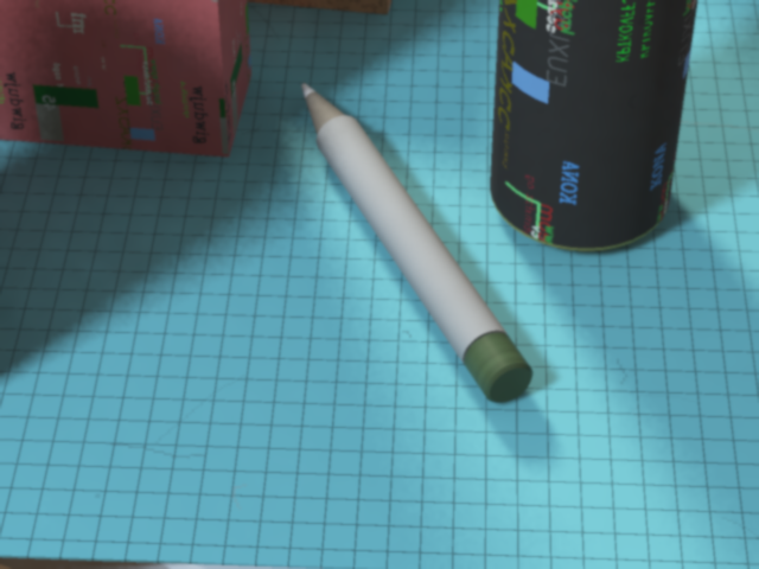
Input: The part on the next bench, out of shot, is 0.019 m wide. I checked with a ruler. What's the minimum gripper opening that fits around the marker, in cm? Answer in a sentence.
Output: The span of the marker from edge to edge is 1.4 centimeters.
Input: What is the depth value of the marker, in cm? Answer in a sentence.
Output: The marker is at a depth of 52.6 centimeters.
